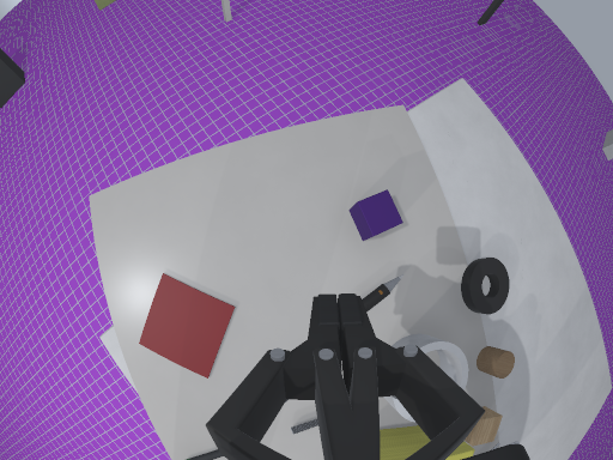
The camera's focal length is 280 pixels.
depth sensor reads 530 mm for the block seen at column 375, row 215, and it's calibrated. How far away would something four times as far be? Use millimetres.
That comes to 2120 mm.
